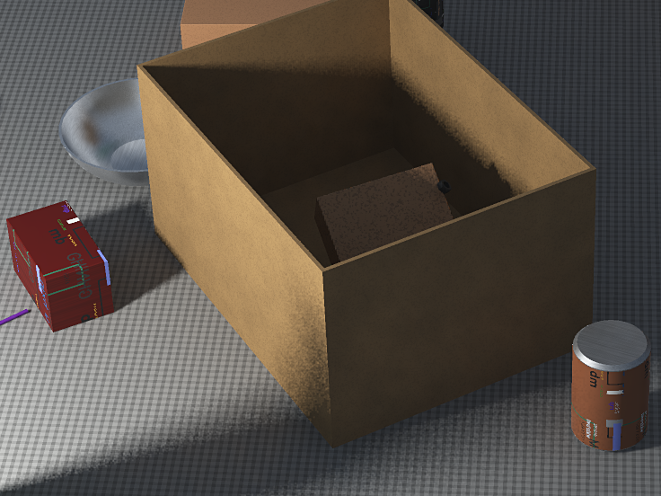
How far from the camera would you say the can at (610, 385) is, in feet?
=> 7.8 feet.
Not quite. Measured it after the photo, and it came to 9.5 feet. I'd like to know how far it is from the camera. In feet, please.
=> 9.5 feet.
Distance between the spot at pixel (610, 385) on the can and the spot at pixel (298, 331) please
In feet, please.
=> 1.2 feet.
